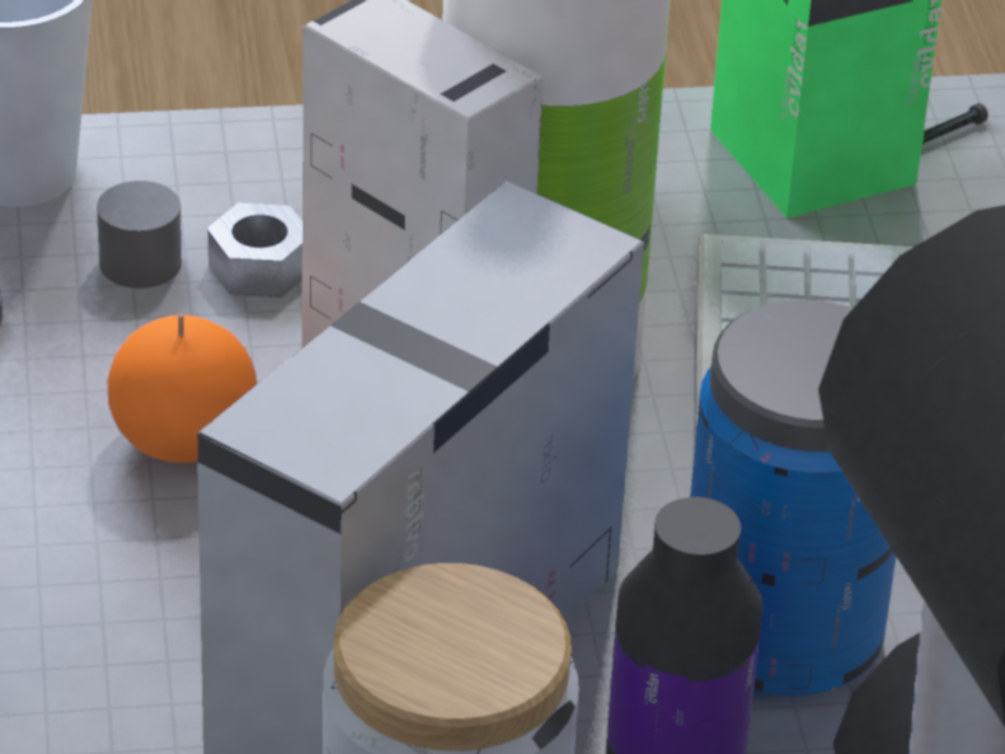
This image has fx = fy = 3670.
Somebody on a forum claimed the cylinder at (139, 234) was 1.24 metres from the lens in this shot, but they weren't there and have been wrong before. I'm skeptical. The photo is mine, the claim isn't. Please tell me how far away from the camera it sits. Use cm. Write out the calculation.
Physical size ≈ 3.5 cm
Opposite edges: (98, 234), (181, 234)
Apparent size = 181 − 98 = 83 px
Distance from the camera = focal length × physical size ÷ apparent size = 3670 × 3.5 ÷ 83 = 154.8 cm
